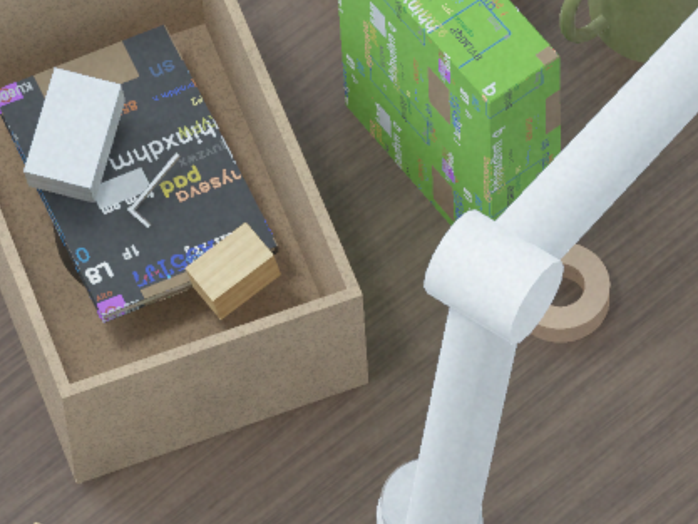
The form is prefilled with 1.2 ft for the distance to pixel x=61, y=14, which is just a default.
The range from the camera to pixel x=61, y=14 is 12.4 ft.
